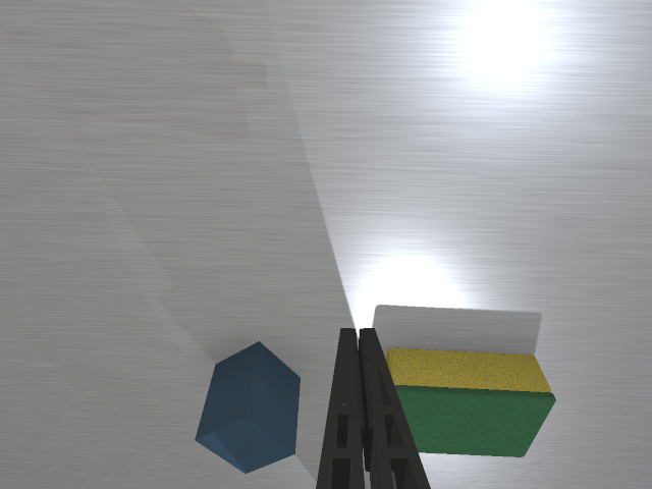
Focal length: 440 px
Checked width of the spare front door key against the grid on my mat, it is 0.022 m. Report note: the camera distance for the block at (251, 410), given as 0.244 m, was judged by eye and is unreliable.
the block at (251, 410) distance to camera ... 0.285 m.
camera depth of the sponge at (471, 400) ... 0.304 m.
